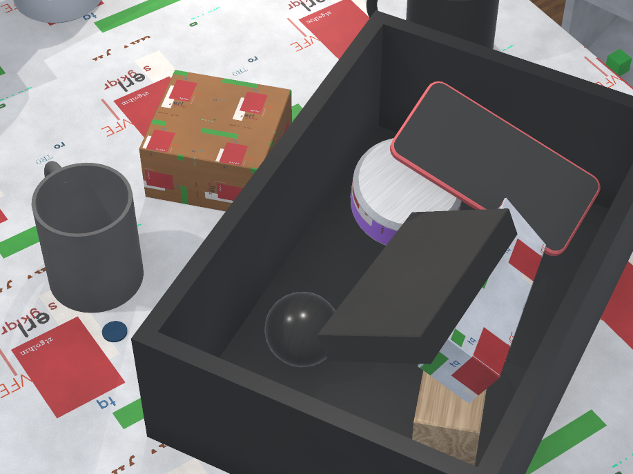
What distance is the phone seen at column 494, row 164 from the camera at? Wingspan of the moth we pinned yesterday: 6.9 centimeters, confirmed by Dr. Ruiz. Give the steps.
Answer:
Physical size ≈ 15.2 cm
Edge pixels: (410, 114), (581, 222)
Apparent size = √((581 − 410)² + (222 − 114)²) = 202 px
Focal length ≈ 1440 px
Depth = focal length × physical size / apparent size = 1440 × 15.2 / 202 = 108.4 cm
